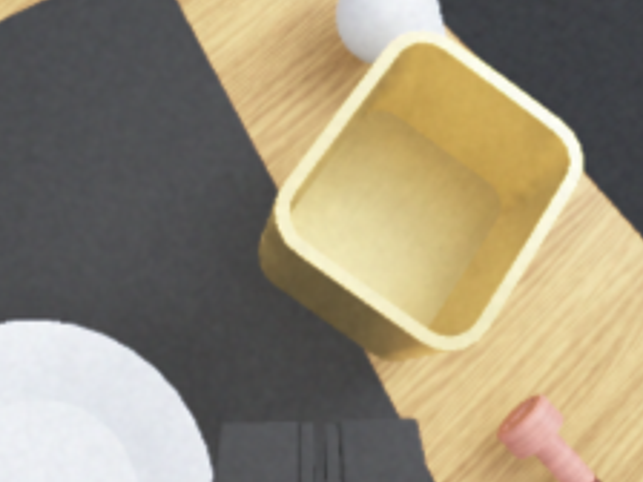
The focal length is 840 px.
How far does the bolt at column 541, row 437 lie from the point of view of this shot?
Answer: The camera sees the bolt at column 541, row 437 at a depth of 37.5 centimeters.
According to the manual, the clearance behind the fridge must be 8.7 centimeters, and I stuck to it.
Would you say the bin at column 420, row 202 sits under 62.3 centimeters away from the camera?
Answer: yes
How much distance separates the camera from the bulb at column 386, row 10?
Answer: Along the camera's viewing axis, the bulb at column 386, row 10 is 38.3 centimeters out.
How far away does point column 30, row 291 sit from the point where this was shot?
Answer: In camera coordinates, point column 30, row 291 has a depth of 38 centimeters.
